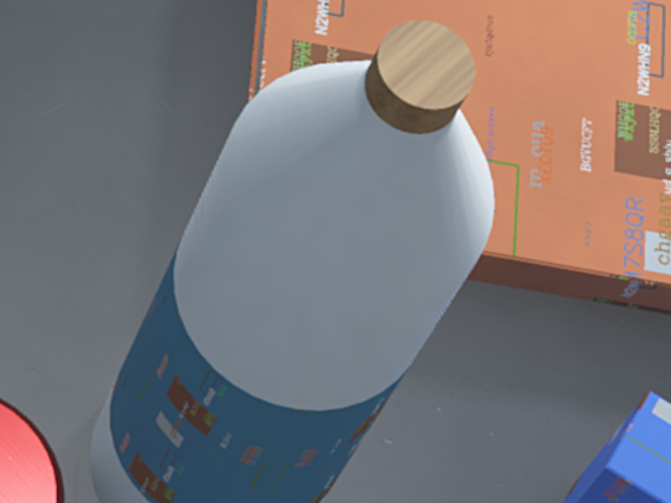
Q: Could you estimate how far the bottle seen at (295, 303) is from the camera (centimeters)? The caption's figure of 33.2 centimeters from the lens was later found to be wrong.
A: 105.7 centimeters
